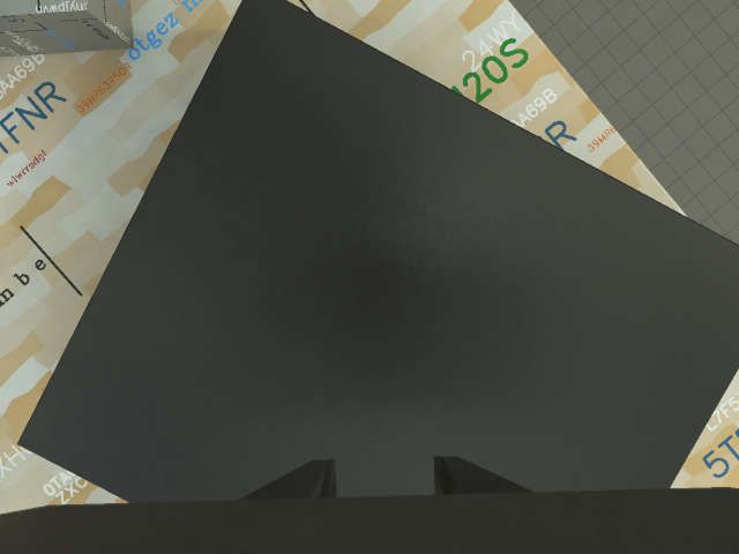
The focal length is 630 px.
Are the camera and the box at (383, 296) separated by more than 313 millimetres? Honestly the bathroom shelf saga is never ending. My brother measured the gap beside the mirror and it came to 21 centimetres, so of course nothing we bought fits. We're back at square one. no
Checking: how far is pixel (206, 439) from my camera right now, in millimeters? 272 millimetres
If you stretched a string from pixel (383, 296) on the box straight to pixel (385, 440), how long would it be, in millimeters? 62 millimetres
